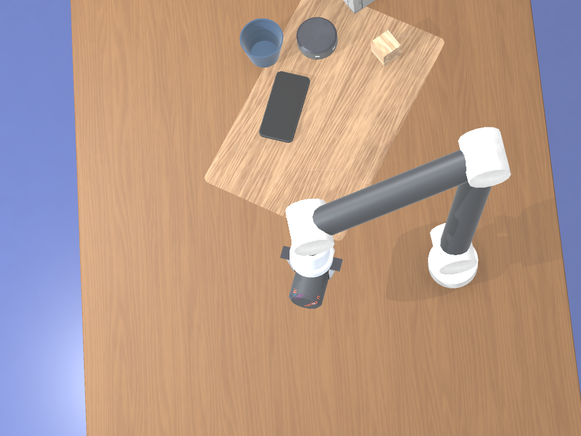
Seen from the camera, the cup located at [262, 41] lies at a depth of 4.21 m.
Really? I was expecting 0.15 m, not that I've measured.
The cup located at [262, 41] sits 4.21 m from the camera.
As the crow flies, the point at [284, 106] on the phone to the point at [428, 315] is 0.54 m.
